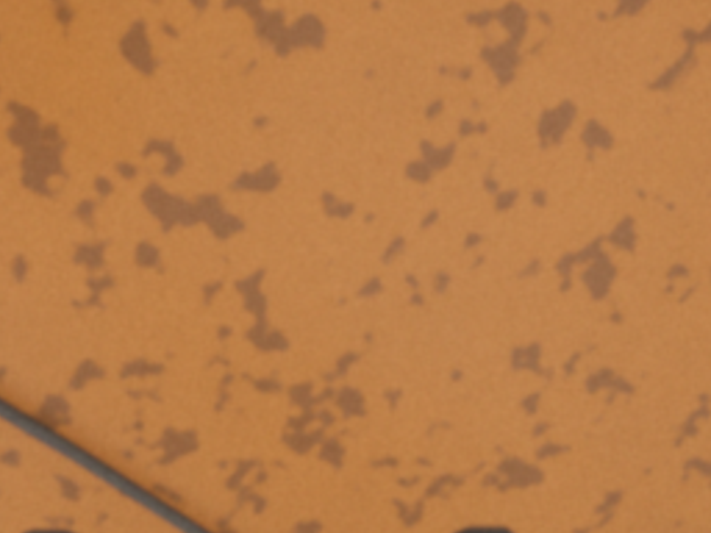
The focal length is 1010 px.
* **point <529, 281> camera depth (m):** 0.234
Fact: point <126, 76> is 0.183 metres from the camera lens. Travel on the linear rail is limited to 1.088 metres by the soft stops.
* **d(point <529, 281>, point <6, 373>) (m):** 0.113
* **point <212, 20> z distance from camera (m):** 0.184
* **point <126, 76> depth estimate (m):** 0.183
